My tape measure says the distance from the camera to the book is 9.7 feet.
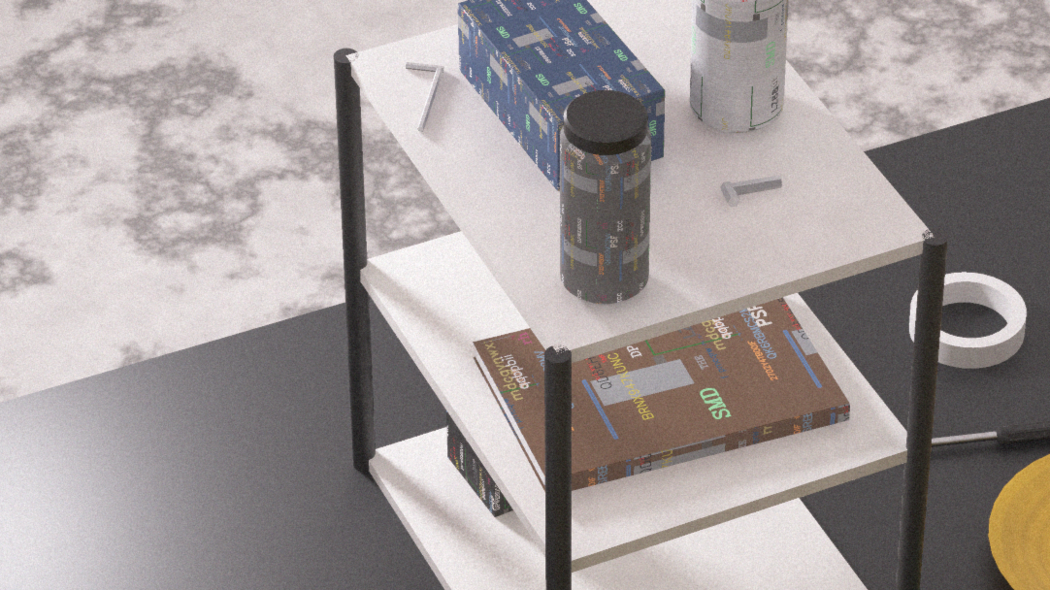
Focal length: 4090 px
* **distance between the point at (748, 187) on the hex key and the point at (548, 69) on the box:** 0.5 feet
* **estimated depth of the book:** 9.7 feet
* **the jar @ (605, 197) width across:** 0.2 feet
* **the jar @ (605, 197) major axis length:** 0.5 feet
